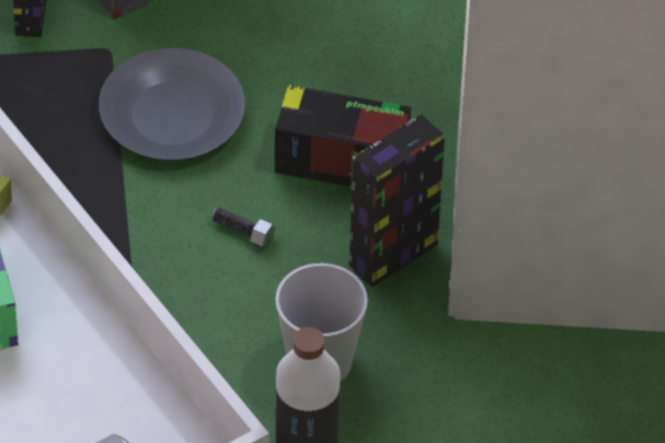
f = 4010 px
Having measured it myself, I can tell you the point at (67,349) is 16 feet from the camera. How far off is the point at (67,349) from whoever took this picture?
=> From what you told me, 16 feet.
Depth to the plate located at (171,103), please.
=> 16.8 feet from the camera.
